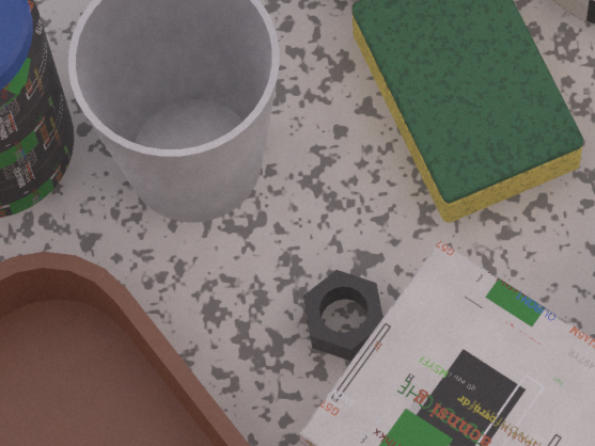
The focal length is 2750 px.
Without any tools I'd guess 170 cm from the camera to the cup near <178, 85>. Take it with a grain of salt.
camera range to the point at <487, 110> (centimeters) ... 119.3
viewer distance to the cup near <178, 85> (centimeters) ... 121.9
